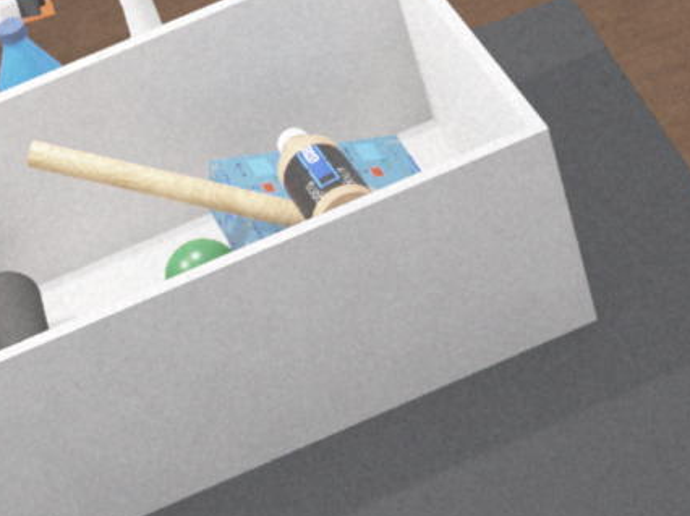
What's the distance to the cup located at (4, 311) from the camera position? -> The depth is 2.7 meters.
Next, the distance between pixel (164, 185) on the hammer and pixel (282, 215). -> Somewhere around 0.1 meters.
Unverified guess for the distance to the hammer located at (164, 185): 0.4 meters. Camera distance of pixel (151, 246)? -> Its depth is about 2.8 meters.
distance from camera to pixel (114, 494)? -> Around 2.5 meters.
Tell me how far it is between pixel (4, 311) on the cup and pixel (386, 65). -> They're about 0.5 meters apart.
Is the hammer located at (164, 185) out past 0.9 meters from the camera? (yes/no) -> Yes.
